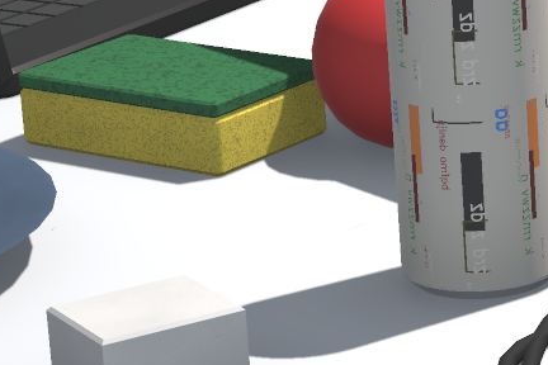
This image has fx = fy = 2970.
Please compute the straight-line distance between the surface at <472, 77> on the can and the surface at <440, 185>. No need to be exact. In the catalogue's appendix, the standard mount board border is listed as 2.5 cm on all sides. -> 4 cm
